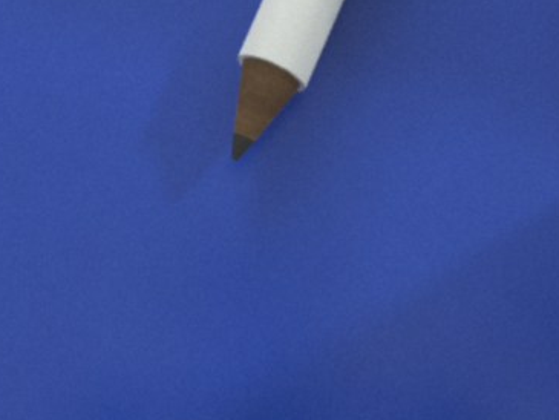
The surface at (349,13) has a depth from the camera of 16 centimetres.
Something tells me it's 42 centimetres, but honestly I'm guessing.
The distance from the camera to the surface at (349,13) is 16 centimetres.
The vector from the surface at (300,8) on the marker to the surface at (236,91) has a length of 2.3 centimetres.
